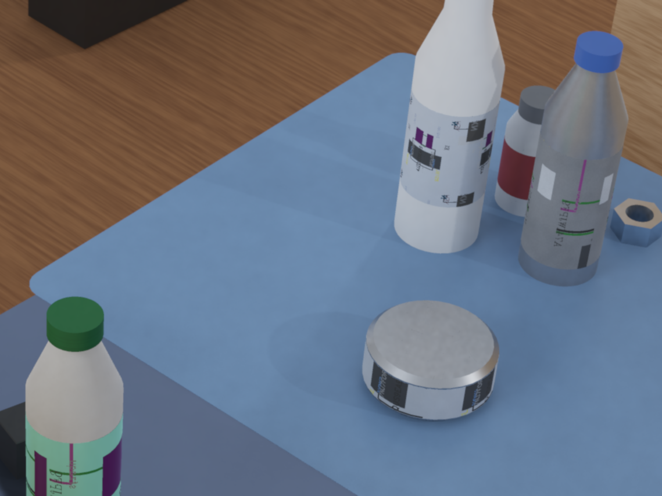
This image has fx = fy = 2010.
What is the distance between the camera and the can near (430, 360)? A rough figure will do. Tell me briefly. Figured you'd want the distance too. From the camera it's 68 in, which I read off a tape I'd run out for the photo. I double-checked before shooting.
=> From what you told me, 68 in.
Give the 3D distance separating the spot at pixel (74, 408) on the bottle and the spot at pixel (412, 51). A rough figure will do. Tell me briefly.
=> Straight line: 101 in.
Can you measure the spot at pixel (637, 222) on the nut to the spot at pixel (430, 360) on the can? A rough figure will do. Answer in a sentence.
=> It comes to 13 in.
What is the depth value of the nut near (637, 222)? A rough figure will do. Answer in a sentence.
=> The depth is 77 in.
